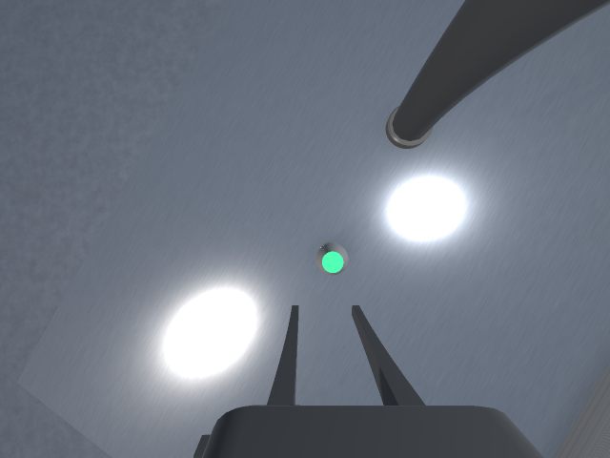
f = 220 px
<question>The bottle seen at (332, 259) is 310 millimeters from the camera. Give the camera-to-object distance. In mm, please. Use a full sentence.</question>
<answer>Measured from the camera, the bottle seen at (332, 259) is 310 millimeters away.</answer>
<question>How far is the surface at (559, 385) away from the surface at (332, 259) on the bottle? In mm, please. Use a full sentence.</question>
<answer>Taking depth into account, the surface at (332, 259) on the bottle and the surface at (559, 385) are 520 millimeters apart.</answer>
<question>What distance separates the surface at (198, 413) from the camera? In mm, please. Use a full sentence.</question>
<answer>The surface at (198, 413) has a depth from the camera of 487 millimeters.</answer>
